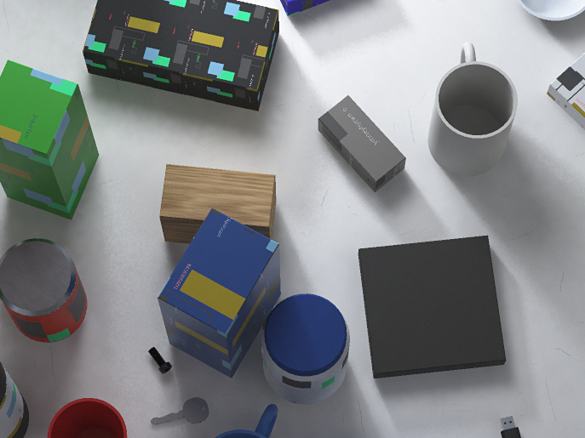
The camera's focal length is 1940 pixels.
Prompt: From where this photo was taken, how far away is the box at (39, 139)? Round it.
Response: about 1.7 m

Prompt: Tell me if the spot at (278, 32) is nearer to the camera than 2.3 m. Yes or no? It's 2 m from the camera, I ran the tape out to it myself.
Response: yes

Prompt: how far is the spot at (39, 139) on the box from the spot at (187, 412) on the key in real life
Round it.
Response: about 0.3 m

